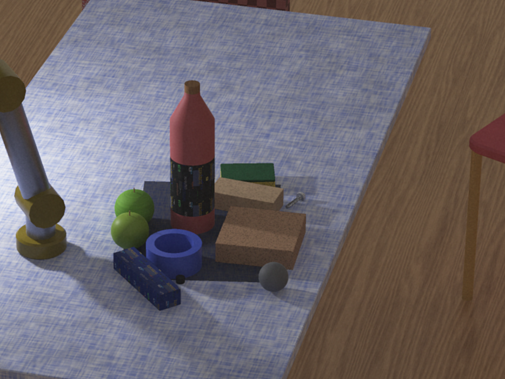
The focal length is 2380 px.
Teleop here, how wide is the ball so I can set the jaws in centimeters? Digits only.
5
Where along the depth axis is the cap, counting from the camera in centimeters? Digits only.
455
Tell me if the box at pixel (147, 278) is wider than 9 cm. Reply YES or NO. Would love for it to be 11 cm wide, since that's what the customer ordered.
NO
